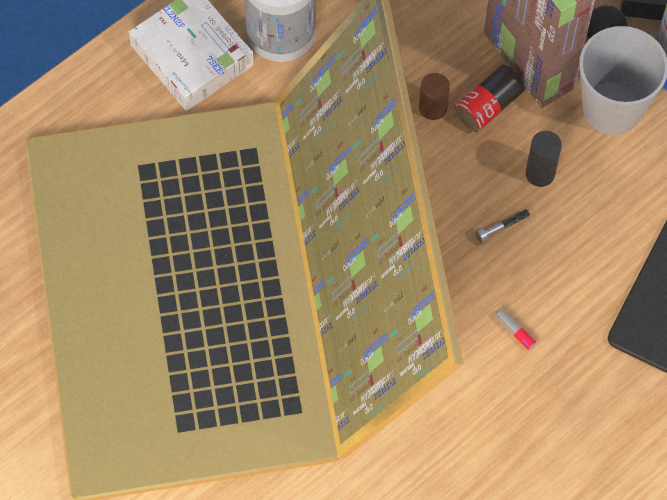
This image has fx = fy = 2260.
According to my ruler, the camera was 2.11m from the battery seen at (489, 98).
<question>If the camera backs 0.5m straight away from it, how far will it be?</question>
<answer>2.61m</answer>
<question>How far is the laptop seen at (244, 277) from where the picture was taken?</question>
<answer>2.06m</answer>
